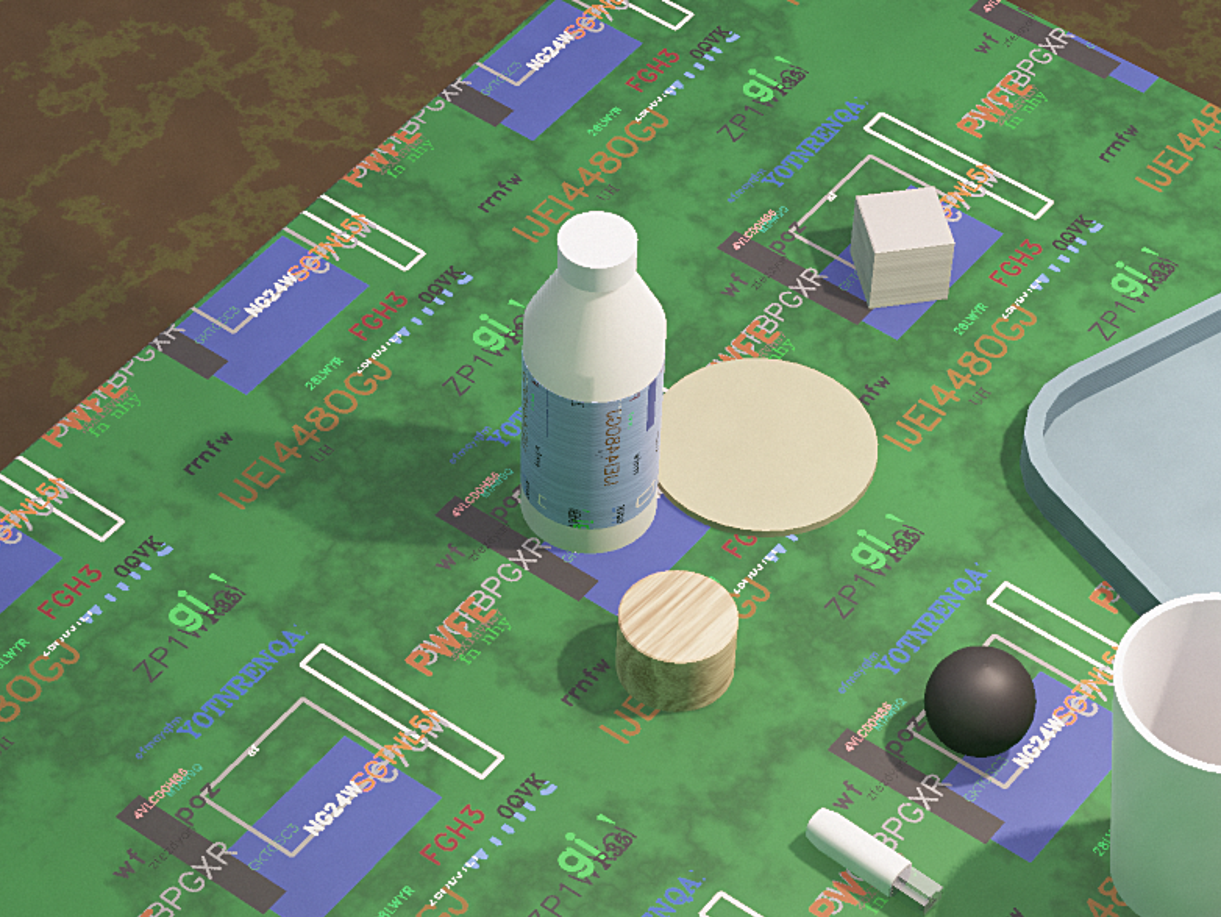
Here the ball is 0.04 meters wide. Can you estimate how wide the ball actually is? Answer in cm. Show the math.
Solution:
Actual size = 4.0 cm (given)
Answer: 4.0 cm
